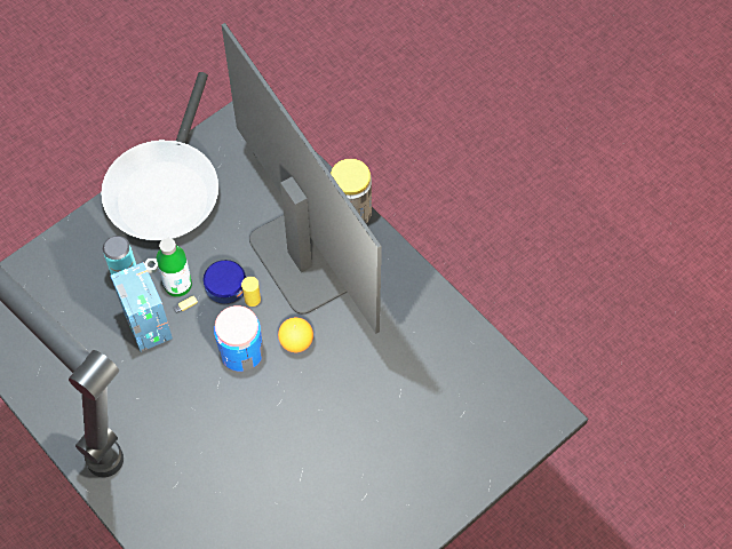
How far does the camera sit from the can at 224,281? The can at 224,281 sits about 8.8 feet away.
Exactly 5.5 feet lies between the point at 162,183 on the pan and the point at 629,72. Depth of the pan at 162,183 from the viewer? 8.8 feet.
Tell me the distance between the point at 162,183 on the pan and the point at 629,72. 5.5 feet, as you mentioned.
